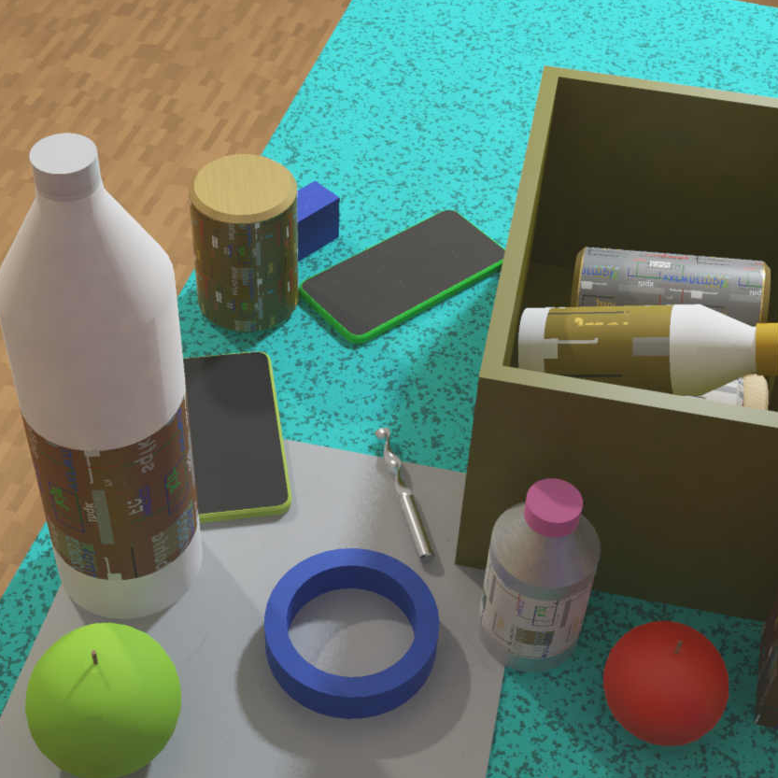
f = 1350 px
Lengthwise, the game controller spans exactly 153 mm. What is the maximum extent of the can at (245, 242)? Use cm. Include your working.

Distance ≈ 95.3 cm
Edge pixels: (241, 154), (247, 331)
Span in the image = √((247 − 241)² + (331 − 154)²) = 177 px
Physical span = distance × span in the image / focal length = 95.3 × 177 / 1350 = 12.5 cm
